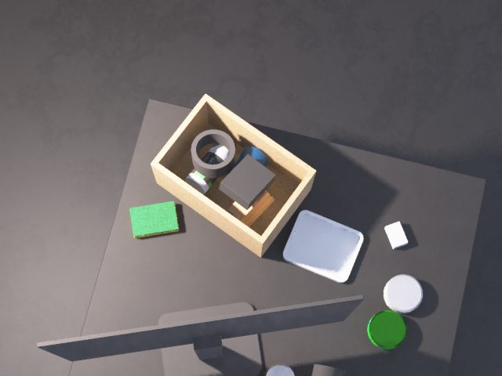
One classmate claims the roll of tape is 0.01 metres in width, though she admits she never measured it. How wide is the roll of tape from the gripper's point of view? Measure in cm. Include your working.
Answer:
Distance from the camera ≈ 215.0 cm
Opposite edges: (191, 153), (234, 153)
Size in pixels = 234 − 191 = 43 px
Focal length ≈ 980 px
Physical size = distance from the camera × size in pixels ÷ focal length = 215.0 × 43 ÷ 980 = 9.4 cm
